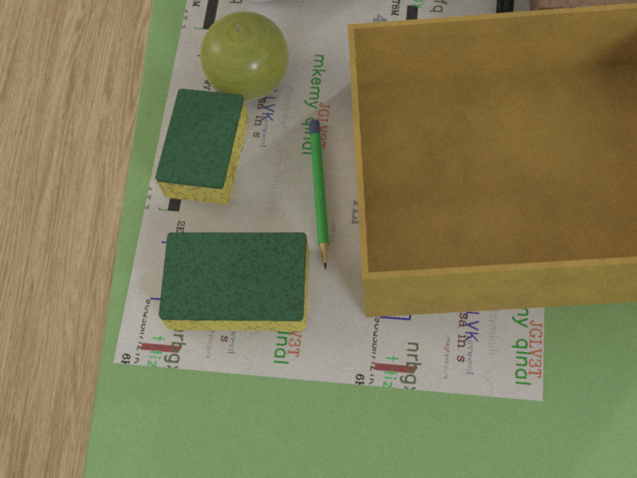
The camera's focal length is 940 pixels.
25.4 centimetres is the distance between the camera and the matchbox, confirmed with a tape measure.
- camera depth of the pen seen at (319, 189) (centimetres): 80.5
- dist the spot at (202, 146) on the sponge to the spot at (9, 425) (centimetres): 92
